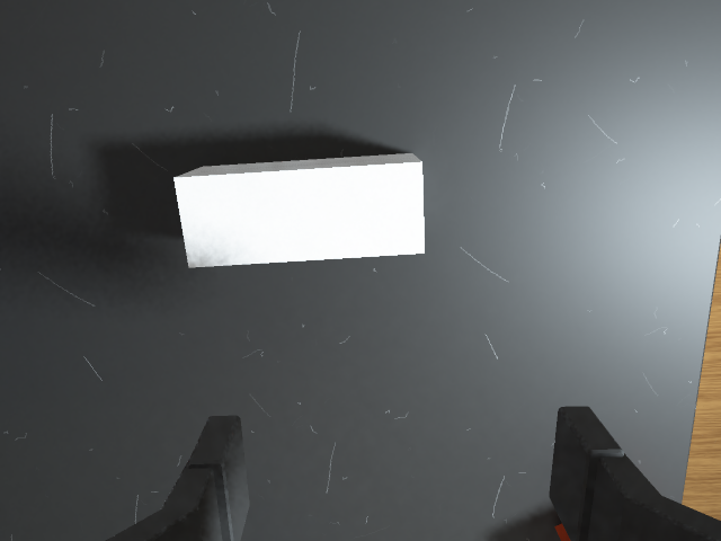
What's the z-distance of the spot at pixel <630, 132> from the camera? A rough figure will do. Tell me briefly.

It's 0.21 m away.

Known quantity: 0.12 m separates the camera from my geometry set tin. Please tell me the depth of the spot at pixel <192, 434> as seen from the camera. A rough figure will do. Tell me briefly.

The spot at pixel <192, 434> sits about 0.25 m away.

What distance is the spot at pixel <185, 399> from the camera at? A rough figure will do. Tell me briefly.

The camera is 0.25 m from the spot at pixel <185, 399>.

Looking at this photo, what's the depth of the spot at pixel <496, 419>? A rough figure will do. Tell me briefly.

That's 0.25 m.

